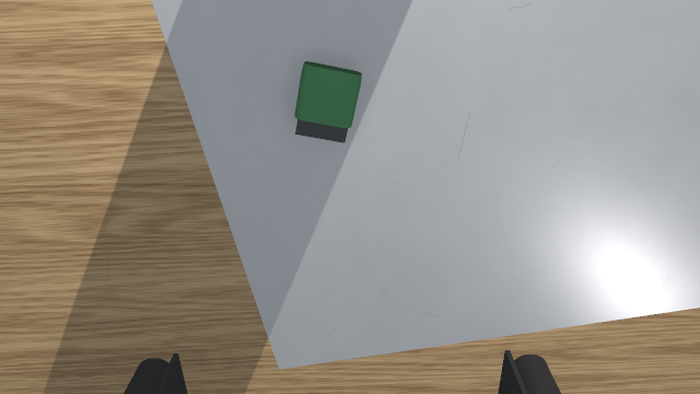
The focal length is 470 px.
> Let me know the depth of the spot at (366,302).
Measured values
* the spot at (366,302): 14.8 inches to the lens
14.8 inches
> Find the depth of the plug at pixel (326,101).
11.2 inches
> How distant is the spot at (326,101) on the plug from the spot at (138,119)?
4.8 inches
